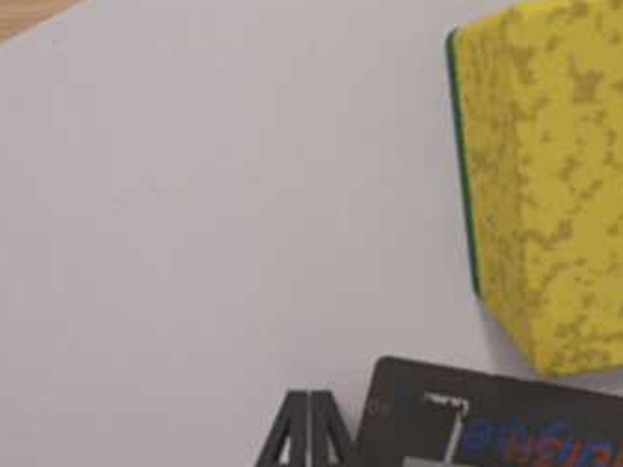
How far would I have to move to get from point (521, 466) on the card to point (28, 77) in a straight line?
5.8 inches

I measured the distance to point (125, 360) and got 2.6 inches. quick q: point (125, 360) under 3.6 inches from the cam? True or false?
True

